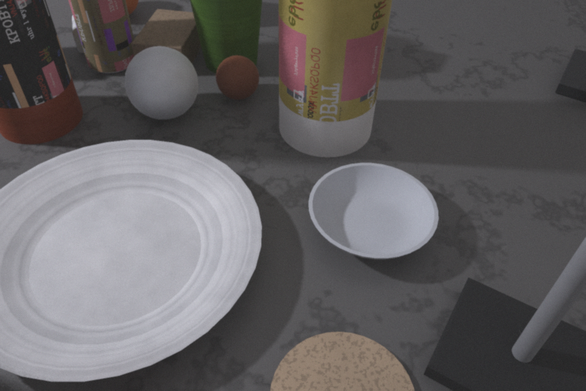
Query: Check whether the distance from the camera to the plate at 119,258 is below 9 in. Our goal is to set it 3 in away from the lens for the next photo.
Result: No.
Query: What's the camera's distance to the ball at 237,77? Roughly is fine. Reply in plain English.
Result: The scene depth at the ball at 237,77 is 19 in.
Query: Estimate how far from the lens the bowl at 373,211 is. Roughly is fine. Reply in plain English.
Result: The range from the camera to the bowl at 373,211 is 16 in.
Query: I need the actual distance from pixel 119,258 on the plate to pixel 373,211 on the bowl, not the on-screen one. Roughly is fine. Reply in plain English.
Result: The Euclidean distance from pixel 119,258 on the plate to pixel 373,211 on the bowl measures 8 in.
